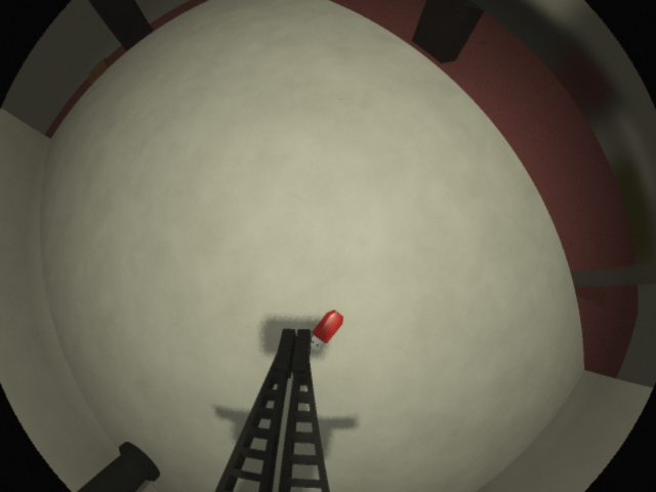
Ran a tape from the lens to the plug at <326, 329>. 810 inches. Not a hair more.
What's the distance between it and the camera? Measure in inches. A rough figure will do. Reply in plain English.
I think there's been a mix-up: it looks like 7 inches, not 810 inches.
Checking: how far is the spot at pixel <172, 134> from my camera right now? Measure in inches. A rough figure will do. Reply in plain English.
Around 9 inches.
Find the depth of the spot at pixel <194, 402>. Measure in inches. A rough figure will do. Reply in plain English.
Estimated at 7 inches.
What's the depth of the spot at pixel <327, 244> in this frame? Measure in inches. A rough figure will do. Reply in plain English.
8 inches, roughly.
